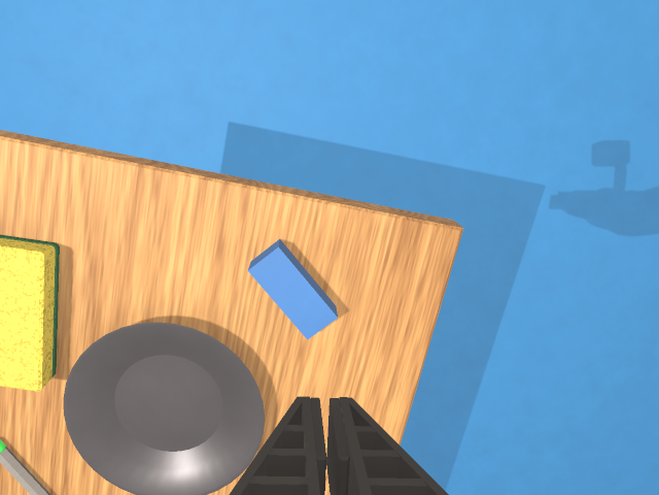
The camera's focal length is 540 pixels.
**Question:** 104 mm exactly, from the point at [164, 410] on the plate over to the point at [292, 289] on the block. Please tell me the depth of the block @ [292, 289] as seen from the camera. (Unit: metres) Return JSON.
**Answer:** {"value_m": 0.259}

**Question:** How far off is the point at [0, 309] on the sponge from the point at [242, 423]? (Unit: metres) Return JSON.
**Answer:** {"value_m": 0.135}

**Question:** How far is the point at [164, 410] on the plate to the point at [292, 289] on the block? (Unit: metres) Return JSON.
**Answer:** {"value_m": 0.104}

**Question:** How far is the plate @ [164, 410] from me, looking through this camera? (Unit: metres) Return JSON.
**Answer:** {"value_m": 0.288}

